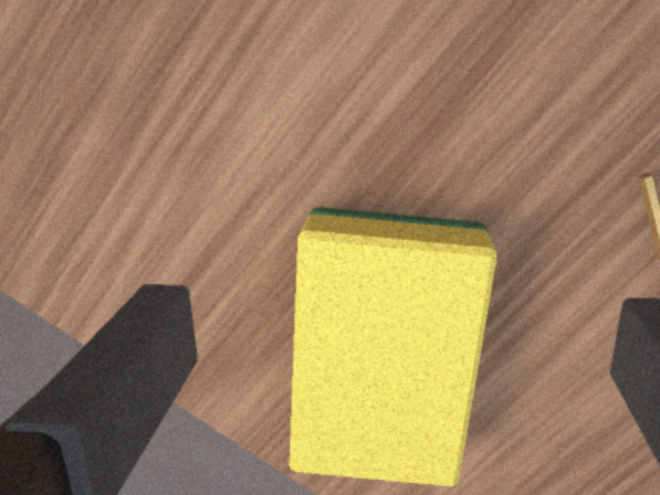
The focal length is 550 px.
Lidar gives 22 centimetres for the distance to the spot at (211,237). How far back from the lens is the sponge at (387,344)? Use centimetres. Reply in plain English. In camera coordinates, the sponge at (387,344) has a depth of 19.6 centimetres.
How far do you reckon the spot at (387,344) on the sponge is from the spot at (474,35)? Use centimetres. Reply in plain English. A straight line from the spot at (387,344) on the sponge to the spot at (474,35) would be 11.2 centimetres long.
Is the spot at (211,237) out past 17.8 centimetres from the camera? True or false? True
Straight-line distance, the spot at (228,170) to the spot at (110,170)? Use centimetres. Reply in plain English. The direct distance between the spot at (228,170) and the spot at (110,170) works out to 4.5 centimetres.
